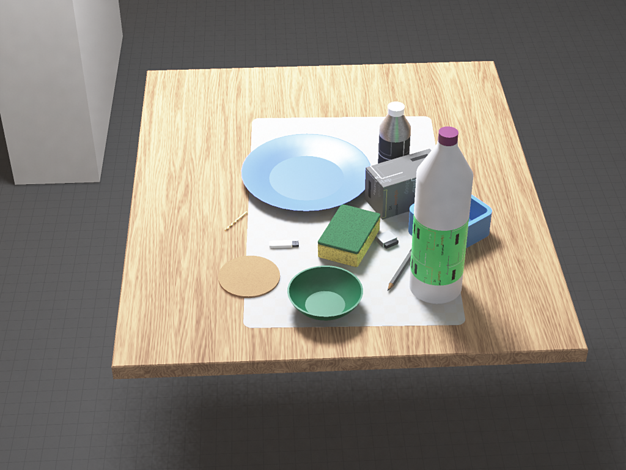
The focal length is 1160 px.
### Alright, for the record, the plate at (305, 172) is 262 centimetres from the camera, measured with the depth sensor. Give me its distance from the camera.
262 centimetres.

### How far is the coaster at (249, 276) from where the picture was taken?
About 234 centimetres.

